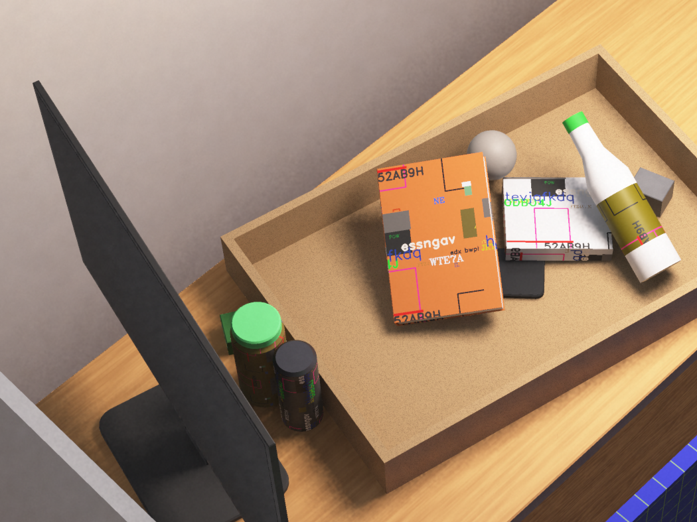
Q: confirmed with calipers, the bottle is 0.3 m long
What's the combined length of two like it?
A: 0.6 m
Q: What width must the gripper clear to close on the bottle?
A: 0.08 m
